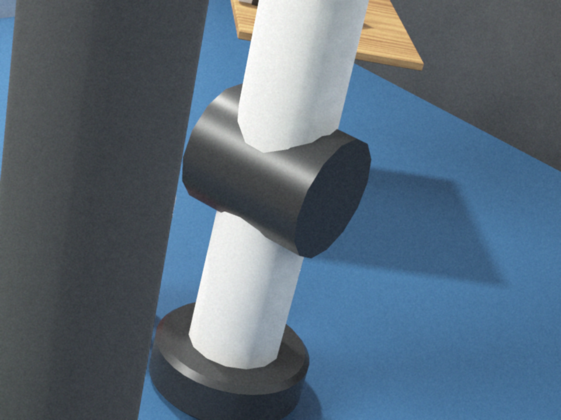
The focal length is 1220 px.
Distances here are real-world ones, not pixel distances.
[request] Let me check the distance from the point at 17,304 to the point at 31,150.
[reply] about 55 mm
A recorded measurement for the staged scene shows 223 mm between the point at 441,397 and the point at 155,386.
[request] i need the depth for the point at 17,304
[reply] about 395 mm
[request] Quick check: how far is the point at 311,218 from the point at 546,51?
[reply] about 669 mm
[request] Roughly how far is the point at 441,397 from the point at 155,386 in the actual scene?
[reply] 223 mm
